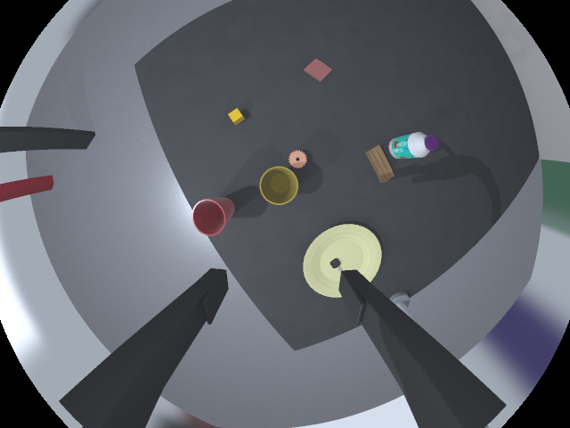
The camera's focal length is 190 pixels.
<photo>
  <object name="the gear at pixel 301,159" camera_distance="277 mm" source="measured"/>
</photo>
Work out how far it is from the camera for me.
277 mm
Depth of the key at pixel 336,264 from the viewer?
326 mm
